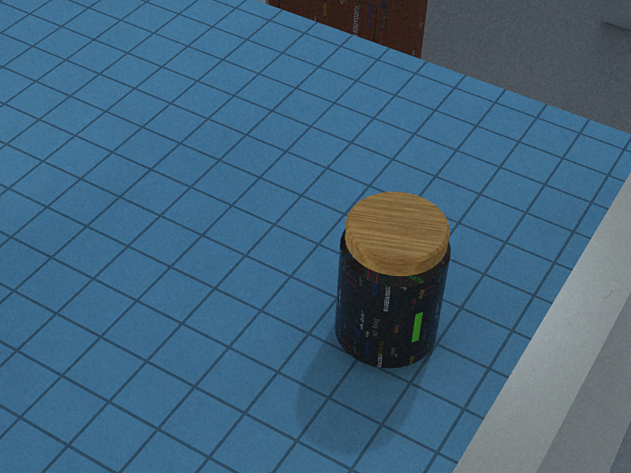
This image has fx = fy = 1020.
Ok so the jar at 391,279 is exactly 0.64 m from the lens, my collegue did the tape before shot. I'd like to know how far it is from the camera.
0.64 m.
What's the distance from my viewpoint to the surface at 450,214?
~0.818 m.
